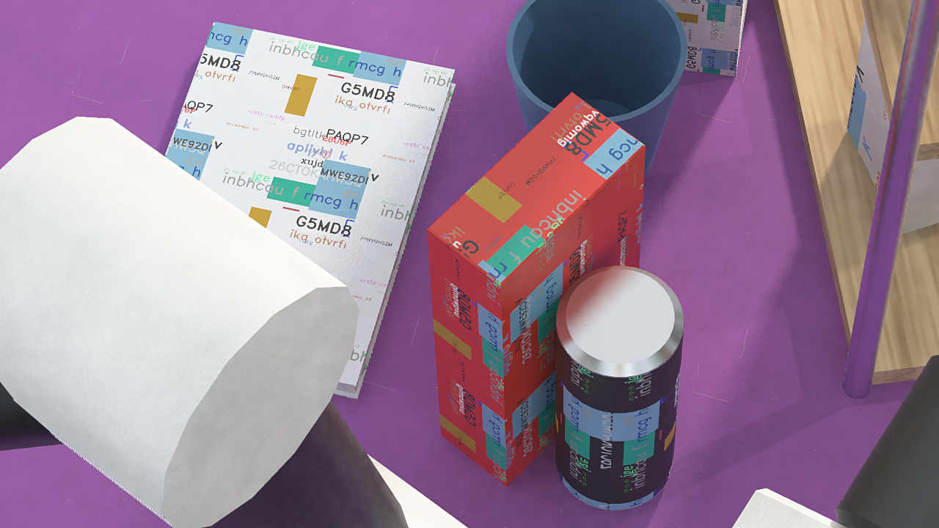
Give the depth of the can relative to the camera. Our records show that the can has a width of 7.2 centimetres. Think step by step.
Actual size = 7.2 cm (from the question)
Endpoints: (556, 387), (679, 388)
Size in the image = sqrt((679 - 556)**2 + (388 - 387)**2) = 123 px
Focal length ~ 2950 px
Distance = focal length * actual size / size in the image = 2950 * 7.2 / 123 = 172.7 cm
